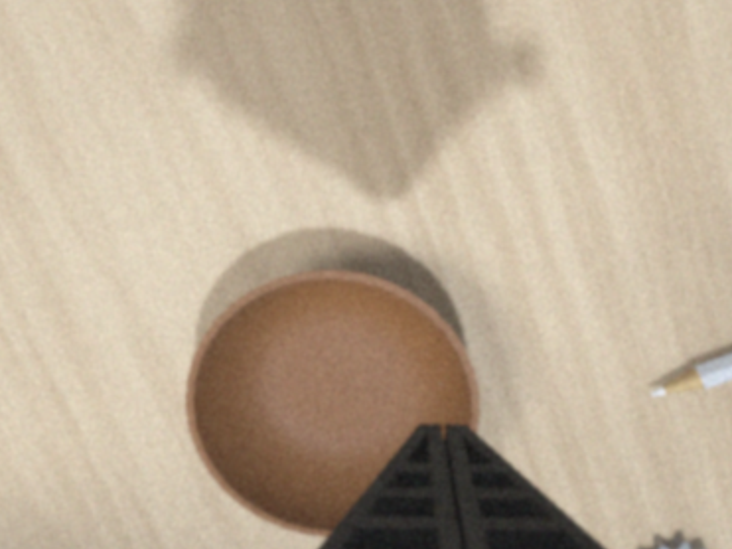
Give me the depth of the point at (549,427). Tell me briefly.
Close to 298 mm.

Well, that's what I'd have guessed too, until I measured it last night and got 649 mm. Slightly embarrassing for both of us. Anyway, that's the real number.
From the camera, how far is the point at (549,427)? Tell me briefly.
The depth is 649 mm.

